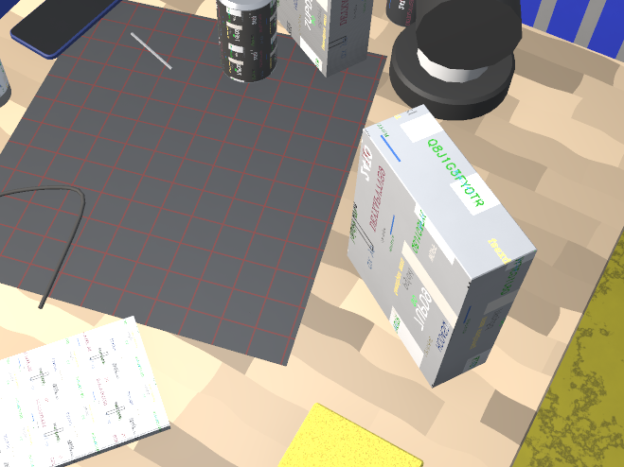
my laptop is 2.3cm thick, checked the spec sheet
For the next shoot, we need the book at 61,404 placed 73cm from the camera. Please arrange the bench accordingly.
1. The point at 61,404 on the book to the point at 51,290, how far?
12.6cm
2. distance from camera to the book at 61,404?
81.9cm
